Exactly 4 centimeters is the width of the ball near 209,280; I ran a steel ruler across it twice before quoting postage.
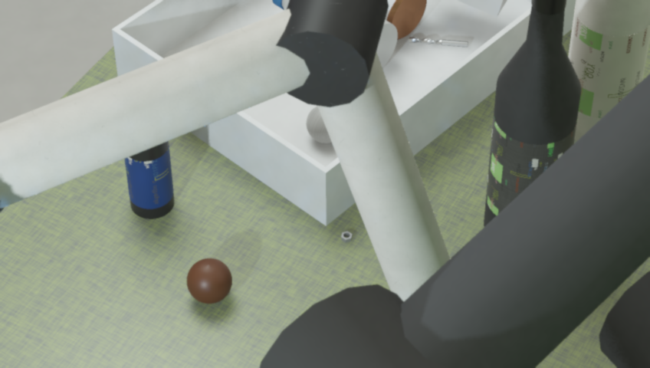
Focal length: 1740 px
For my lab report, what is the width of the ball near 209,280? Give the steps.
Actual span ≈ 4.0 cm (from the question)
No estimate is needed, so the answer is 4.0 cm.
